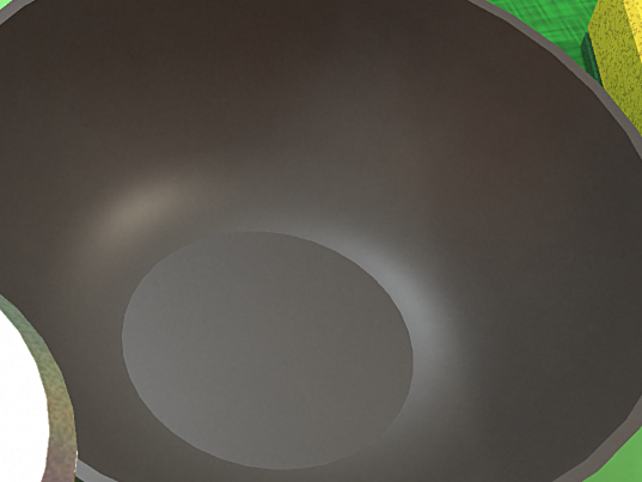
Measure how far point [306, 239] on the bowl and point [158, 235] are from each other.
About 1.4 in.
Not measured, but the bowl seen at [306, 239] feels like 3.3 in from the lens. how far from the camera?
About 15.5 in.
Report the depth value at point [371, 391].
About 14.5 in.
